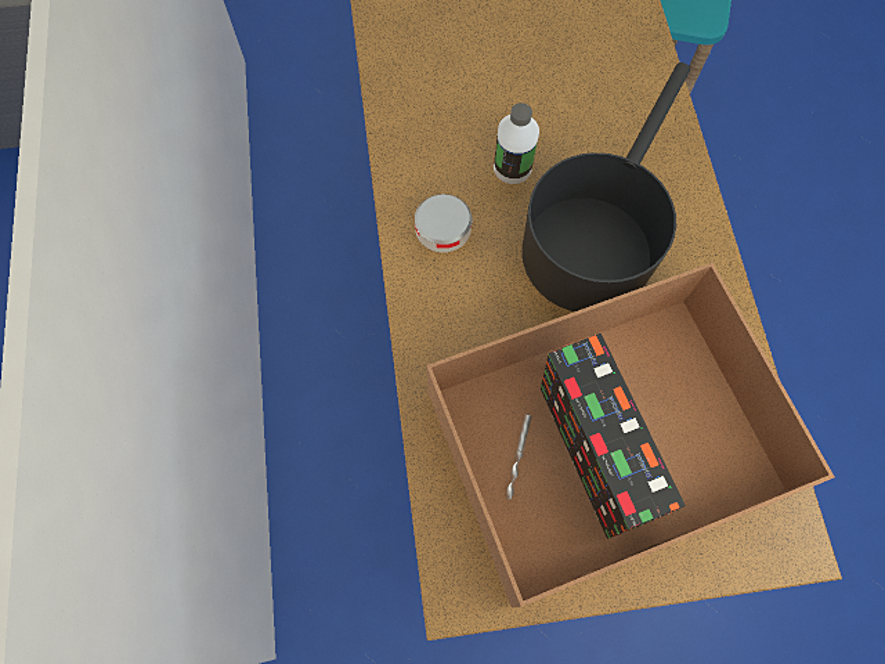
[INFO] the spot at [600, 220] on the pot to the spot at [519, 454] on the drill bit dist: 0.384 m.
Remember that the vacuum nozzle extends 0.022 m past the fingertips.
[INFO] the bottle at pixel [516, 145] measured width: 0.058 m.
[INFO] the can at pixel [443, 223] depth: 1.08 m.
